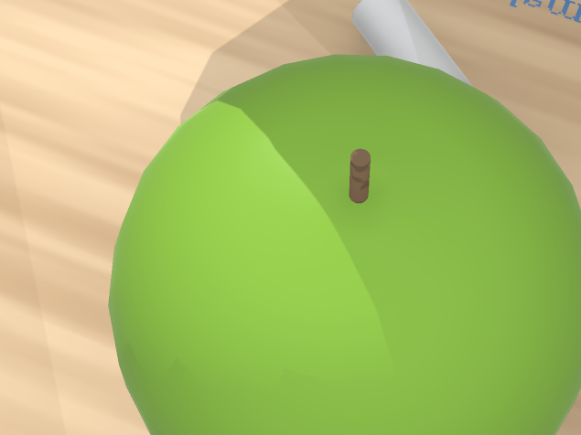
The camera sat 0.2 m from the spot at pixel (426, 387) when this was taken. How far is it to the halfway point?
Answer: 0.1 m.
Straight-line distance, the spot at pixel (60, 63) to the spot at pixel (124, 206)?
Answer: Approximately 0.033 m.
